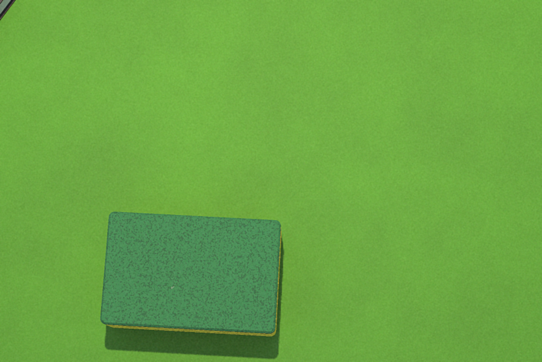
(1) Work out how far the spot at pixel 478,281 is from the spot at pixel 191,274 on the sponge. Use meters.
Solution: 0.158 m.
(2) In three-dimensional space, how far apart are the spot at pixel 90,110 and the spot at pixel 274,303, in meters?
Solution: 0.157 m.
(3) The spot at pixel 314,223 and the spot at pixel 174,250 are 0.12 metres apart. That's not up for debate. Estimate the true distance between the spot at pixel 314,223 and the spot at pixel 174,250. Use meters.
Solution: 0.12 m.
